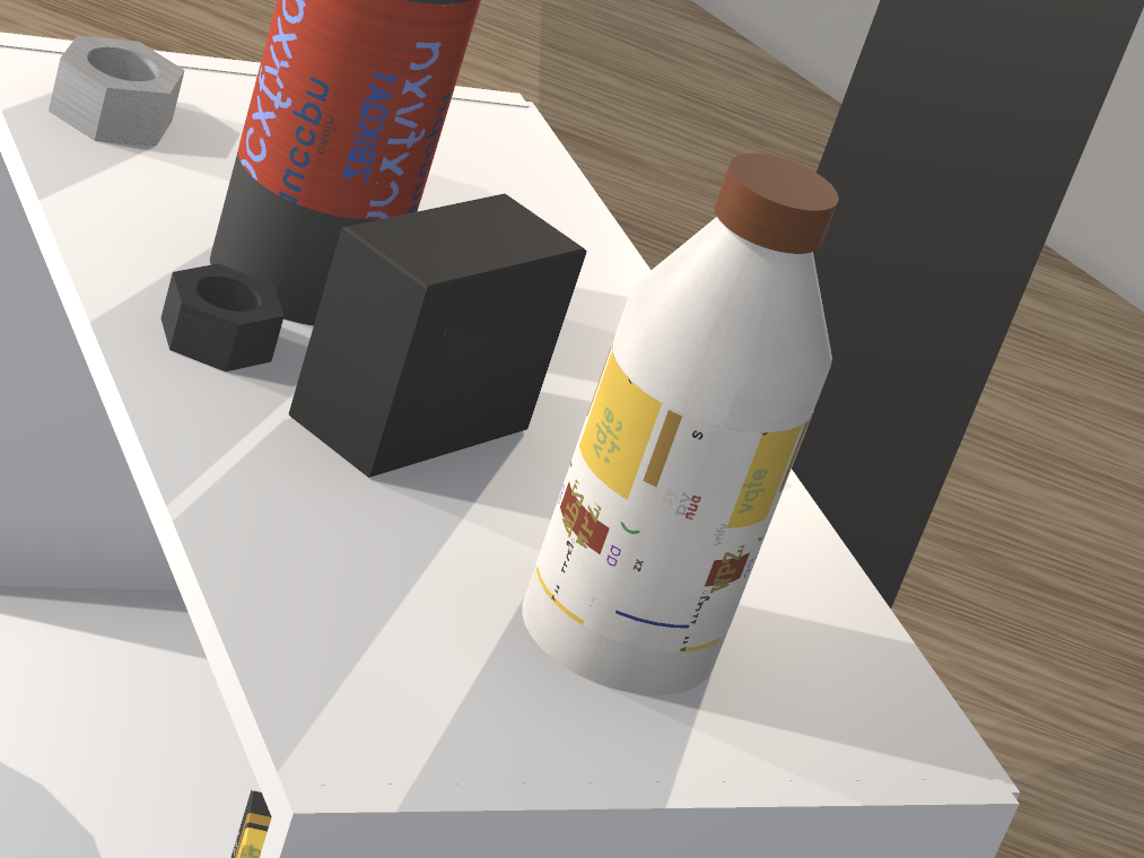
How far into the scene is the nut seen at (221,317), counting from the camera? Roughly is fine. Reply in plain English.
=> The camera is 87 centimeters from the nut seen at (221,317).
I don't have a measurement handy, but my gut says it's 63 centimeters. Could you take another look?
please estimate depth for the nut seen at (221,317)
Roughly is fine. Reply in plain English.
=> It's roughly 87 centimeters from the lens.
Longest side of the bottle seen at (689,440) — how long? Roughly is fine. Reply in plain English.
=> About 15 centimeters.
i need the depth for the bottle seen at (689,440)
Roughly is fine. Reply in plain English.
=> It's about 76 centimeters away.
